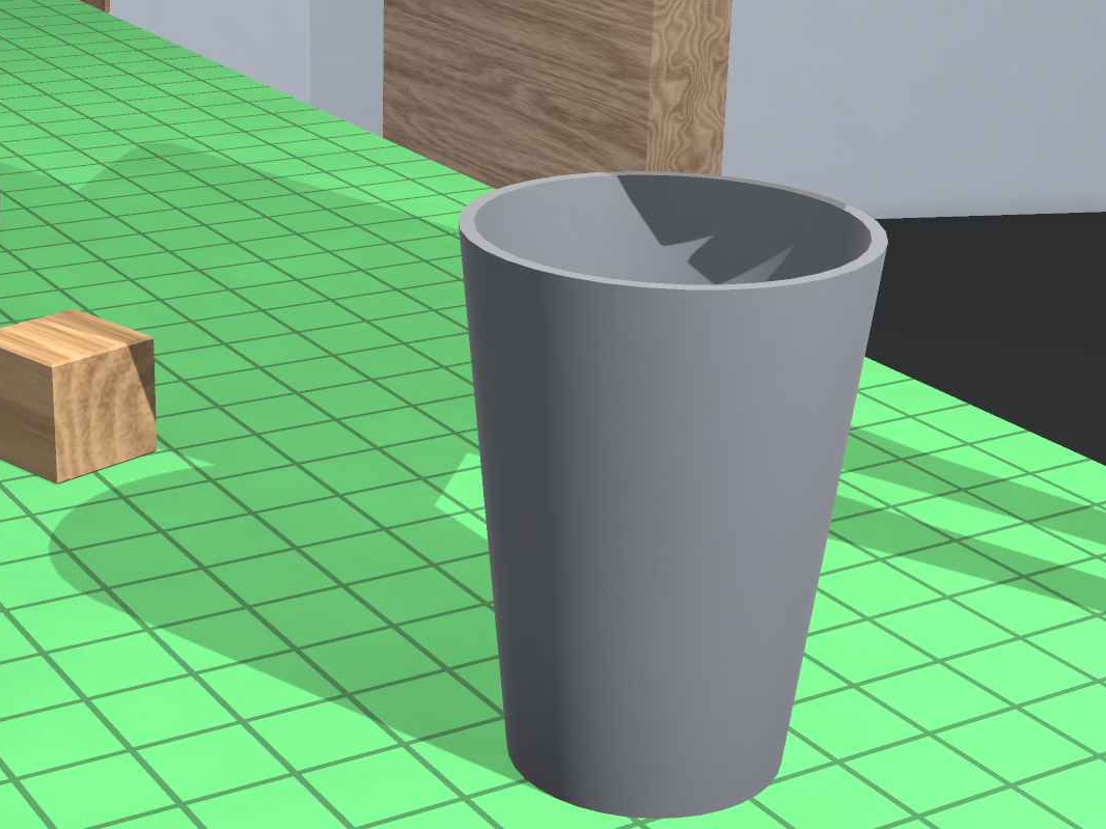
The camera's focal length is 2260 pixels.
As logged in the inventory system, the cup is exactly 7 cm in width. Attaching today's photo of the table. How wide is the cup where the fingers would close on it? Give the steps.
Real size = 7.0 cm (as stated)
Answer: 7.0 cm
